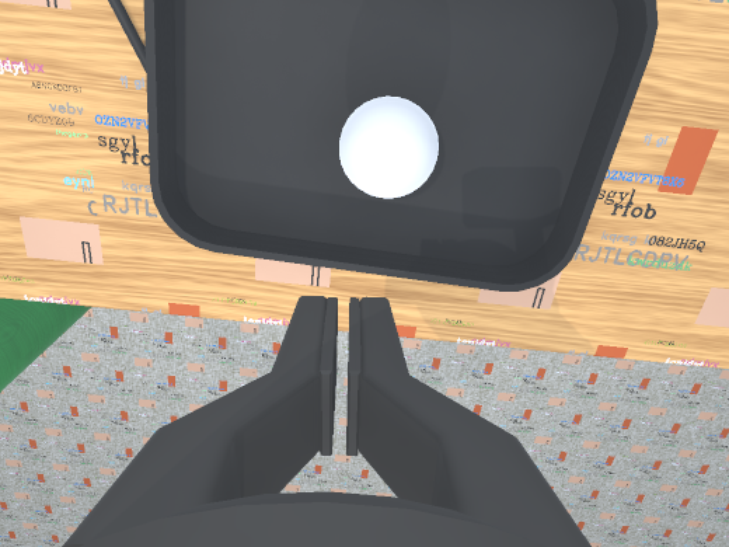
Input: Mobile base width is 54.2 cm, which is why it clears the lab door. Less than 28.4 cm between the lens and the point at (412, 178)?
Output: Yes.
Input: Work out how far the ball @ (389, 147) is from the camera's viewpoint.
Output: 22.9 cm.
